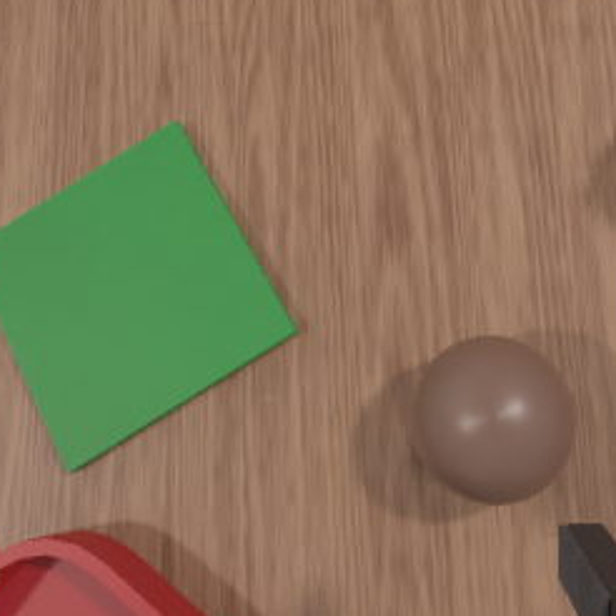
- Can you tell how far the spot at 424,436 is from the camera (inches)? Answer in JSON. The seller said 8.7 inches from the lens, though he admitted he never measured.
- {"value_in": 9.4}
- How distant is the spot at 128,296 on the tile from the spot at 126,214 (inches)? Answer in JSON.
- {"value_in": 1}
